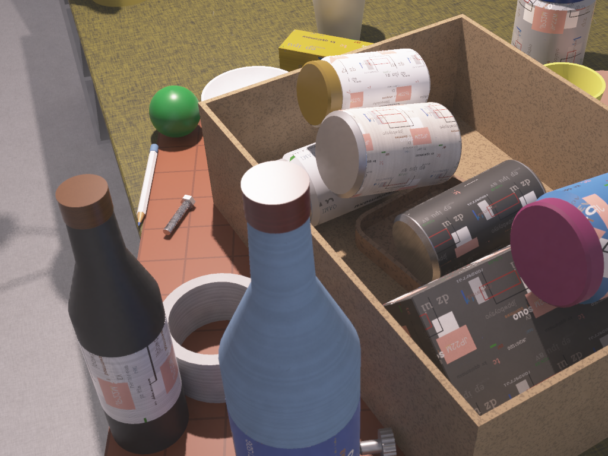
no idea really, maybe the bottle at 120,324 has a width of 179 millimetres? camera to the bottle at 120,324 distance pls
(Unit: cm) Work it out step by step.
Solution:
Actual size ≈ 5.8 cm
Endpoints: (74, 329), (161, 298)
Size in pixels = √((161 - 74)² + (329 - 298)²) = 92 px
Focal length ≈ 800 px
Depth = focal length × actual size / size in pixels = 800 × 5.8 / 92 = 50.4 cm
